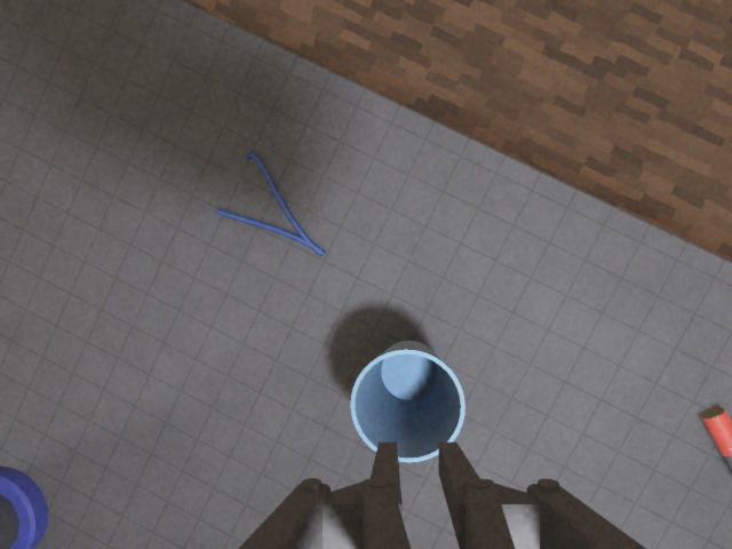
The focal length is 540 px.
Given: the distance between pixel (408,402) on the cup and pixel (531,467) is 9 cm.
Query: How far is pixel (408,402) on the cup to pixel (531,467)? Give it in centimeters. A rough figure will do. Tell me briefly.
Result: 9 cm
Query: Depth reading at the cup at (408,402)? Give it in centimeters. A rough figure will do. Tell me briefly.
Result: The depth is 35 cm.
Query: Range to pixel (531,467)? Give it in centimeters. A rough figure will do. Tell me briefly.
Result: The camera is 35 cm from pixel (531,467).
